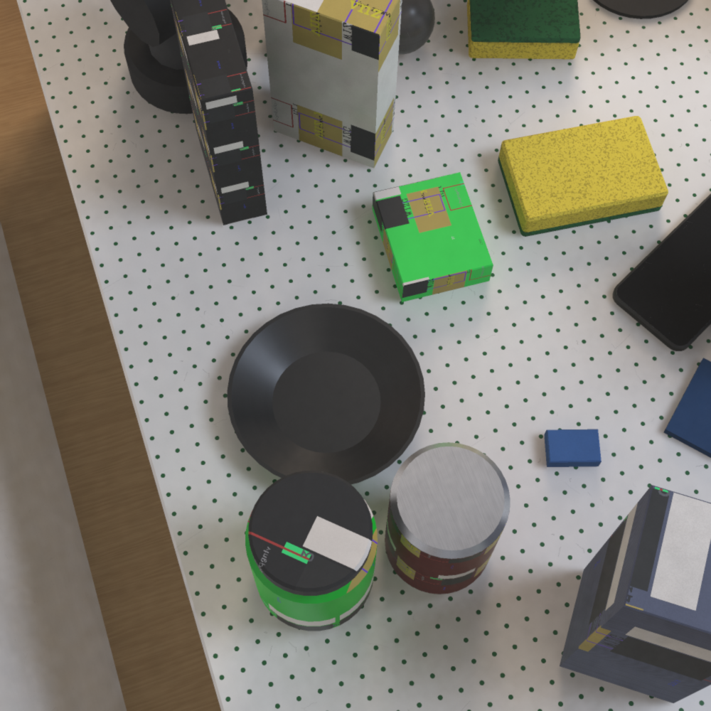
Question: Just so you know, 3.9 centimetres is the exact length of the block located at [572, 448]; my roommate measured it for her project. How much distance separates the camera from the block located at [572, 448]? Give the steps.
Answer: Real size ~ 3.9 cm (from the question)
Edges: (545, 448), (599, 448)
Size in pixels = 599 - 545 = 54 px
Focal length ~ 1190 px
Distance = focal length * real size / size in pixels = 1190 * 3.9 / 54 = 85.9 cm
